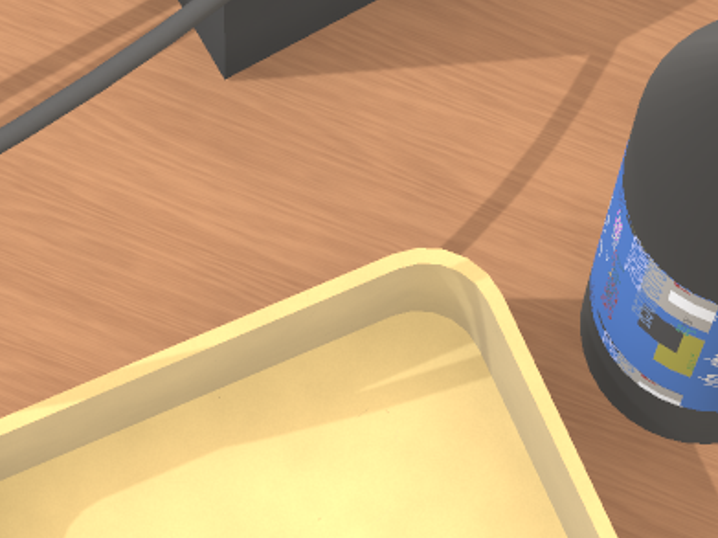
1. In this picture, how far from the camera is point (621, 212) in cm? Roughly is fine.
119 cm
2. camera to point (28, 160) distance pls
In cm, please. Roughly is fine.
134 cm
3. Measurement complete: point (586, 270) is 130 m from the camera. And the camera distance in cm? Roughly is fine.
130 m can't be right. It looks like about 133 cm.
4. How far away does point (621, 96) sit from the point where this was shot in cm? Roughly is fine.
135 cm
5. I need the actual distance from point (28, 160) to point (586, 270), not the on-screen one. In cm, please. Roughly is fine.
18 cm
